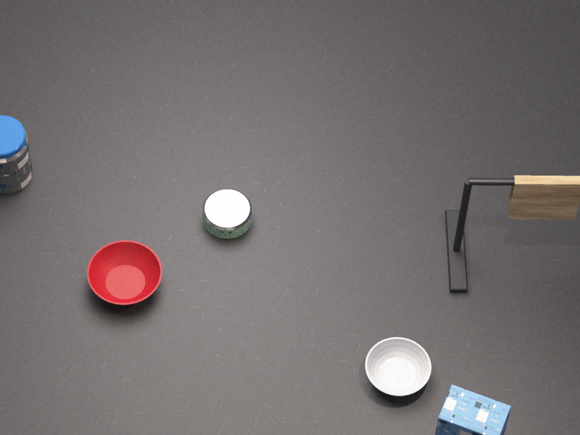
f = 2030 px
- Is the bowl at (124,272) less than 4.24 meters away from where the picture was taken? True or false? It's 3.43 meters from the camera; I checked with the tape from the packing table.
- true
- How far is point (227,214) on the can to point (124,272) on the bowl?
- roughly 0.2 meters
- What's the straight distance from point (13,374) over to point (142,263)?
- roughly 0.29 meters
